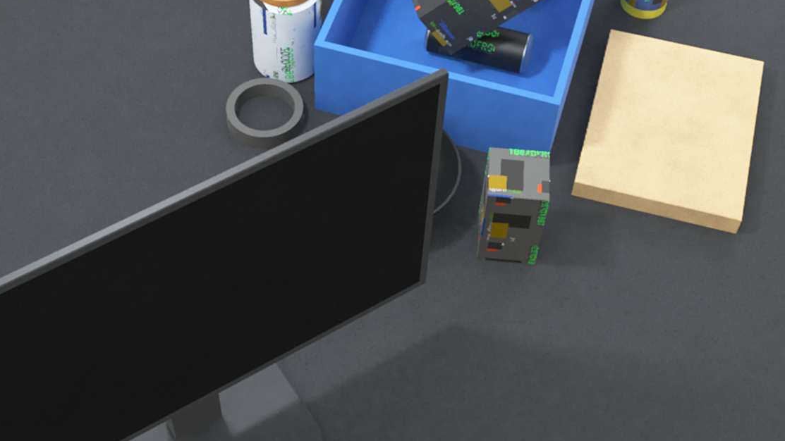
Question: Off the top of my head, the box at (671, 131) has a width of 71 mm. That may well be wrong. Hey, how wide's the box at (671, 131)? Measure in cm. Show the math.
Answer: Distance from the camera ≈ 159.8 cm
Edges: (591, 110), (751, 148)
Apparent span = sqrt((751 - 591)^2 + (148 - 110)^2) = 164 px
Focal length ≈ 1300 px
Real span = distance from the camera * apparent span / focal length = 159.8 * 164 / 1300 = 20.2 cm
